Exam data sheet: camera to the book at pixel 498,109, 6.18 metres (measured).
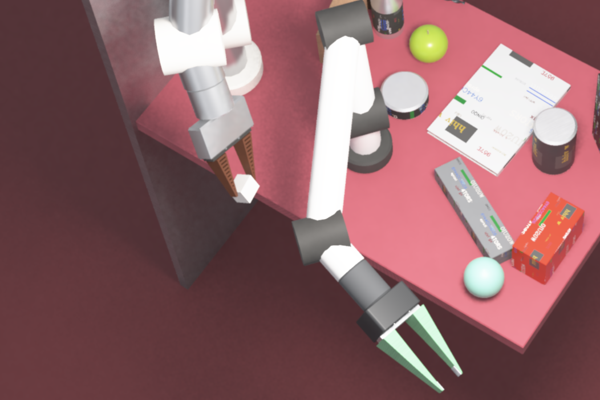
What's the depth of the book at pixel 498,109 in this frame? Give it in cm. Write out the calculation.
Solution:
Depth = 618.0 cm (given)
So the depth is 618.0 cm.
